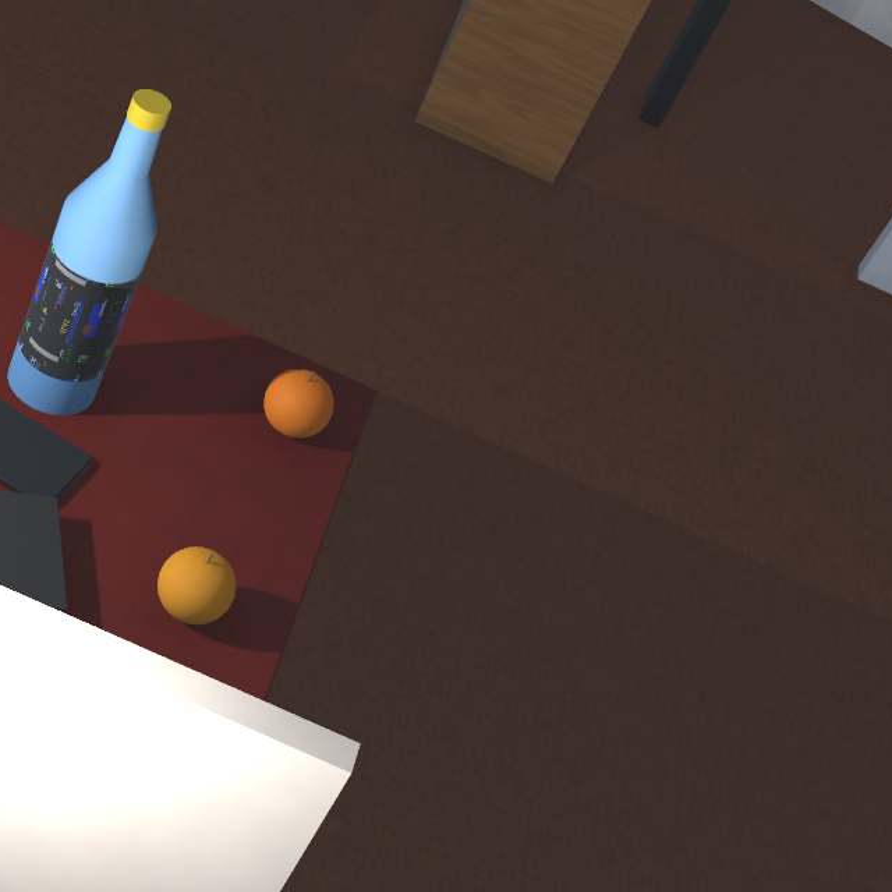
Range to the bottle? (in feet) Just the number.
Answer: 5.2
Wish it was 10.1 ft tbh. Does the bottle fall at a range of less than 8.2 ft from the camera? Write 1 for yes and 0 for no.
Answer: 1
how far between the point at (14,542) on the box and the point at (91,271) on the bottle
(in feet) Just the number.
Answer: 0.7
